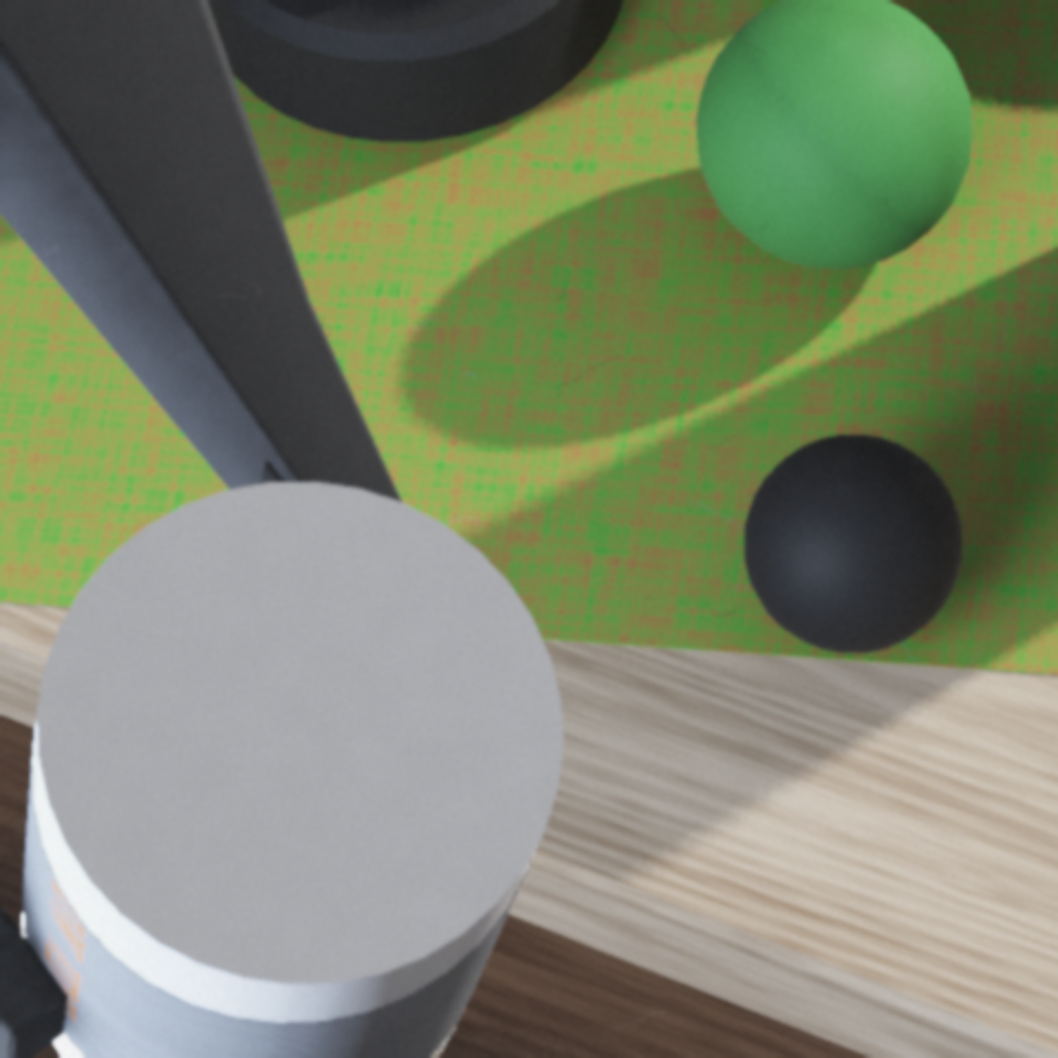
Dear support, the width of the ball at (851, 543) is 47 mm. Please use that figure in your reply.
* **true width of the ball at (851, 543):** 47 mm.
